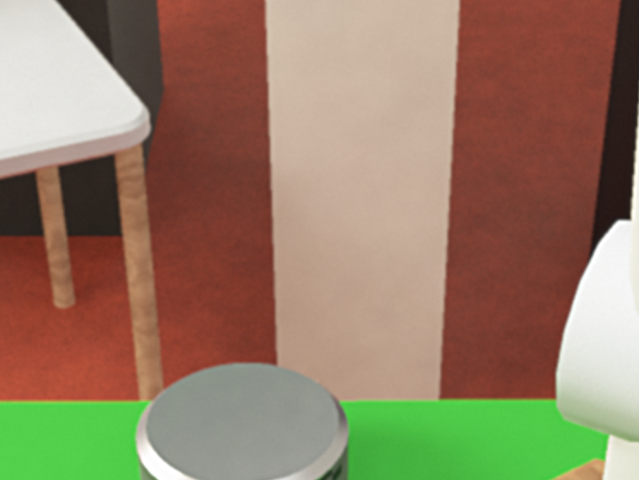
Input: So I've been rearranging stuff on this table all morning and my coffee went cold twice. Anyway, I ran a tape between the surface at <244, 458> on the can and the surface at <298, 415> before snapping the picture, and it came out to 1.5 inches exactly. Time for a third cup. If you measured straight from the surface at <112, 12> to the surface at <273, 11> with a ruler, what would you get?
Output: Straight line: 26.5 inches.
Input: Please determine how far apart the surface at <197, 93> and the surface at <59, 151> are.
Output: 52 inches
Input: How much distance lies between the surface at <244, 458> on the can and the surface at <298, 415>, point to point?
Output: It's 1.5 inches, as stated.
